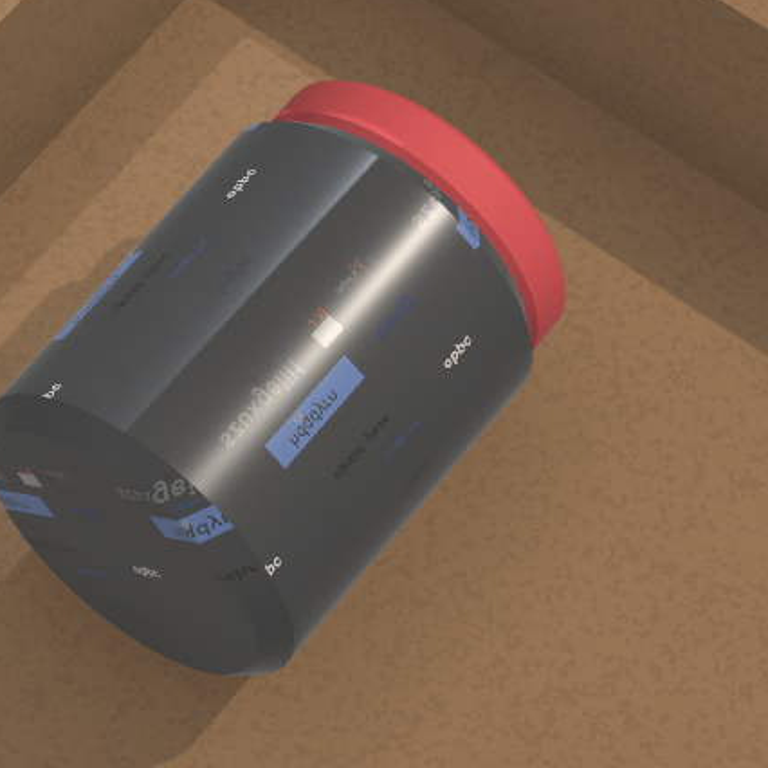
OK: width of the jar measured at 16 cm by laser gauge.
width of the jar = 16 cm
